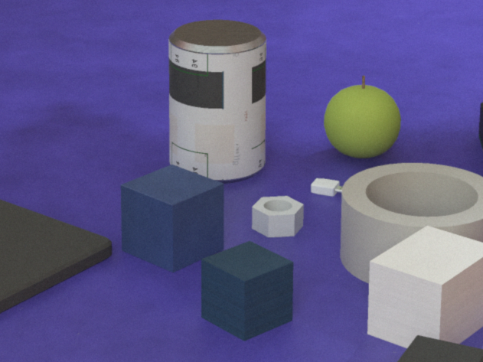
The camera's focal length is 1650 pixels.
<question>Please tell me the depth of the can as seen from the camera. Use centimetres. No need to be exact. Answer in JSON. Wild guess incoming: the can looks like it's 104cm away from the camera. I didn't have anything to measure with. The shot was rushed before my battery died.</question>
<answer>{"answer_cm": 123}</answer>
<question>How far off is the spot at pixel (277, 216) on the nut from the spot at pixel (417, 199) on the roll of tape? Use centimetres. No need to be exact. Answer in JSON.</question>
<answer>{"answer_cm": 10}</answer>
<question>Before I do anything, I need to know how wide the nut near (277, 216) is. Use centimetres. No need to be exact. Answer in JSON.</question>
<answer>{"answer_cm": 4}</answer>
